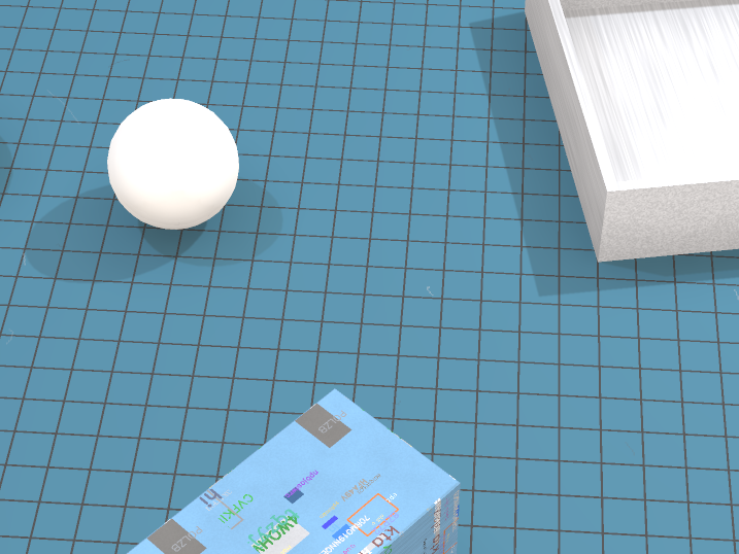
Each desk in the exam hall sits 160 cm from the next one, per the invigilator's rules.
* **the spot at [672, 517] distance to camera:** 79 cm
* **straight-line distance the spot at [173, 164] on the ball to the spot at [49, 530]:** 19.3 cm
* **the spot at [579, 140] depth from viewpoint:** 91.6 cm
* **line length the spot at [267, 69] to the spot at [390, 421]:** 26.4 cm
